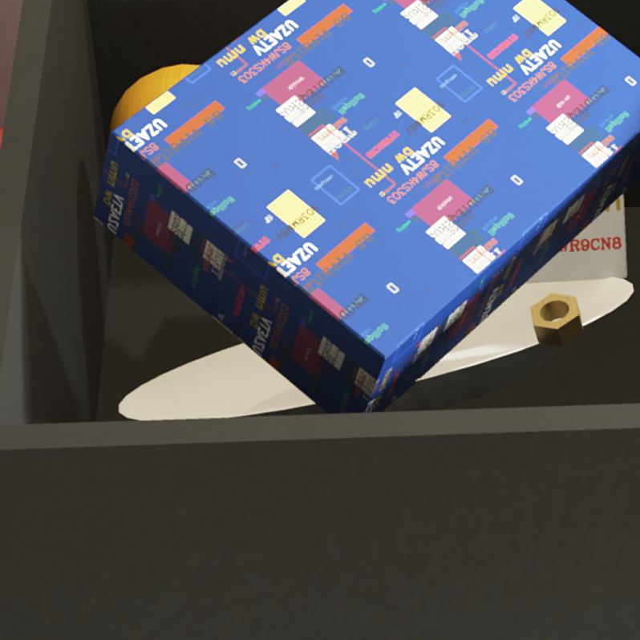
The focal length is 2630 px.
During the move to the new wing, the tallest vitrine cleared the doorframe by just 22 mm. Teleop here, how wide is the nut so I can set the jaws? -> 20 mm.
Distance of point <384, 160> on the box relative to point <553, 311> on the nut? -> 98 mm.
